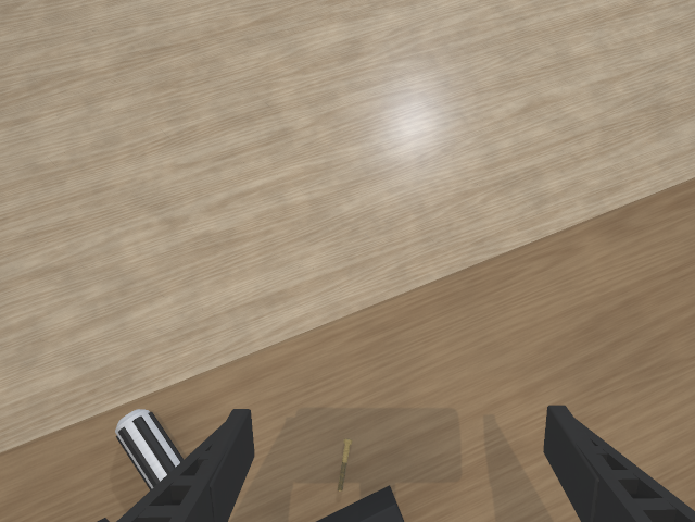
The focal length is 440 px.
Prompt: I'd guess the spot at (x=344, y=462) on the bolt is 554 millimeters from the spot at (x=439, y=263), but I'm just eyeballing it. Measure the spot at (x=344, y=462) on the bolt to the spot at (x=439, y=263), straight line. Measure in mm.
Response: 689 millimeters

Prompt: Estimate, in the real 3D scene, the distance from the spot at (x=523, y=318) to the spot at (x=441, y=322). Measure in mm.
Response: 50 millimeters

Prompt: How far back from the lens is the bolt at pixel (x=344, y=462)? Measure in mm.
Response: 233 millimeters

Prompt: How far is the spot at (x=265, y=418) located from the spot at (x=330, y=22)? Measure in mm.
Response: 1047 millimeters

